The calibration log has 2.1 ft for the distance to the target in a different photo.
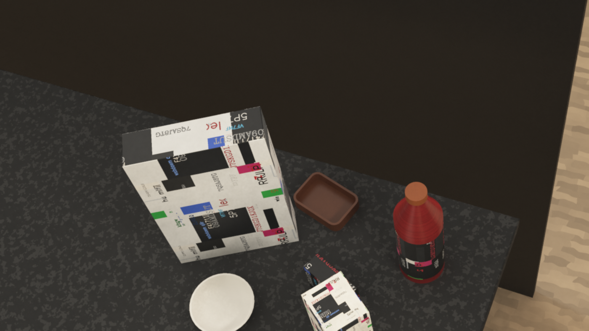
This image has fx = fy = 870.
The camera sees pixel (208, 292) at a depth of 4.5 ft.
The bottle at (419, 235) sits 4 ft from the camera.
